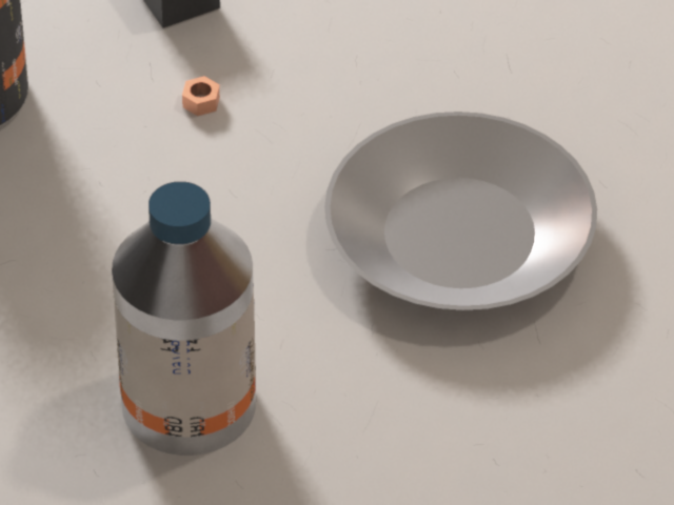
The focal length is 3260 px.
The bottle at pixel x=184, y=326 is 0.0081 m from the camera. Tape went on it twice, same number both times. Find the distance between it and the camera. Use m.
Roughly 1.58 m. The 0.0081 m figure must have the wrong number or unit.
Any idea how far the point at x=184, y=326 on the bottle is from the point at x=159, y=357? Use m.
About 0.03 m.
